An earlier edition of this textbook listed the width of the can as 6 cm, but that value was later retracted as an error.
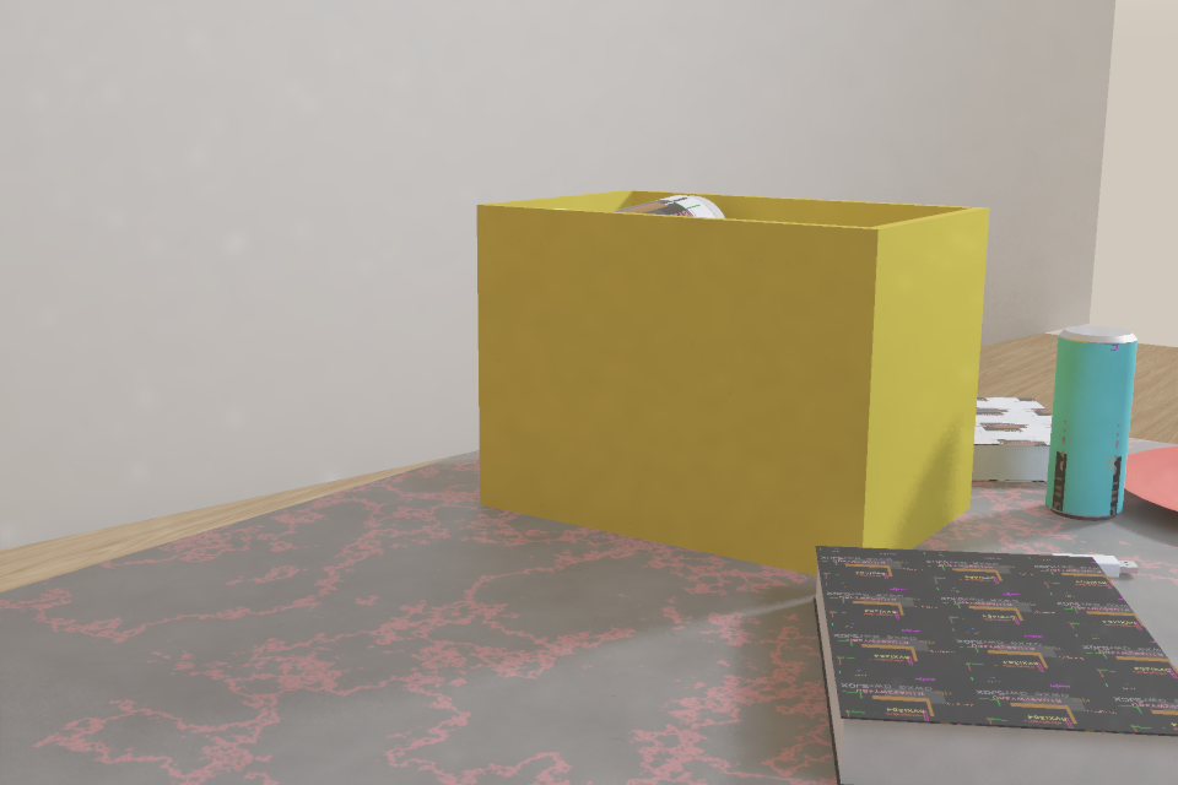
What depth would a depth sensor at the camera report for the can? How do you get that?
Physical size ≈ 5.2 cm
Opposite edges: (1052, 419), (1129, 426)
Size in the image = √((1129 - 1052)² + (426 - 419)²) = 77 px
Focal length ≈ 1390 px
Depth = focal length · physical size / size in the image = 1390 · 5.2 / 77 = 93.9 cm
